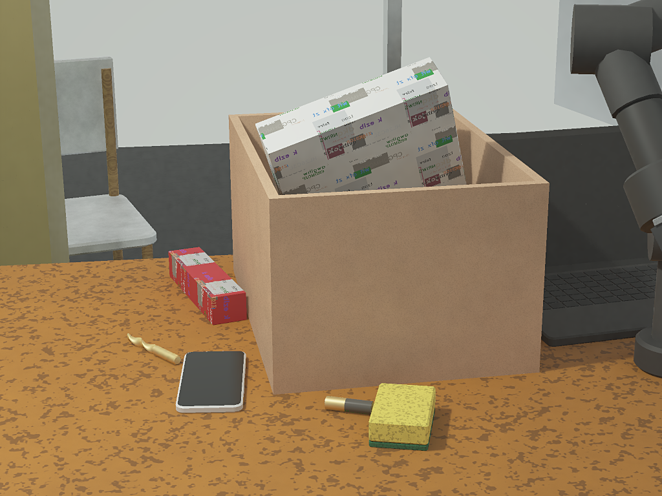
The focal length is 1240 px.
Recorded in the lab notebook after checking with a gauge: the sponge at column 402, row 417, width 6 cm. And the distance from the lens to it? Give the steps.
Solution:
Physical size ≈ 6.0 cm (given)
Edge pixels: (371, 414), (433, 419)
Apparent size = sqrt((433 - 371)^2 + (419 - 414)^2) = 62 px
Distance from the camera = focal length * physical size / apparent size = 1240 * 6.0 / 62 = 120.0 cm
